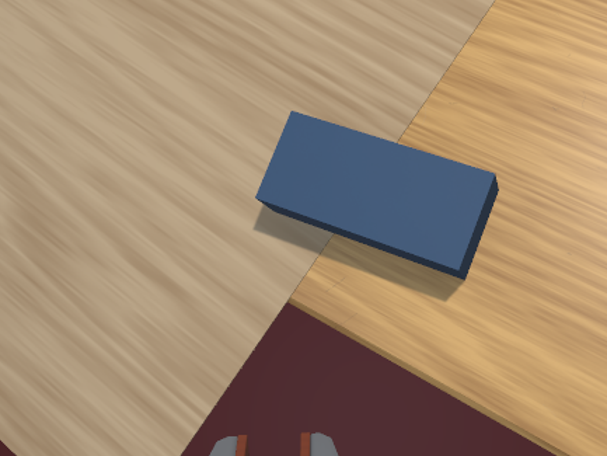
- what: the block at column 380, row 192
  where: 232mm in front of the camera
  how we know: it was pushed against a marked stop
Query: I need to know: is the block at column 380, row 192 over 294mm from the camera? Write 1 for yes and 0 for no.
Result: 0
